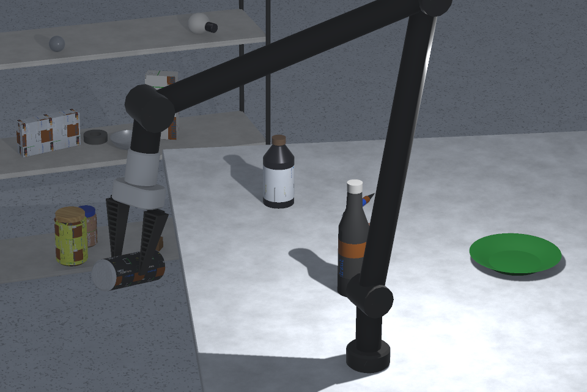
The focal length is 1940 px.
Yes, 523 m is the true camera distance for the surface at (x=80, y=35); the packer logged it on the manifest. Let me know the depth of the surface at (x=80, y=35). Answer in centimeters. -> About 523 centimetres, going by the photo. Is 523 m a typo?
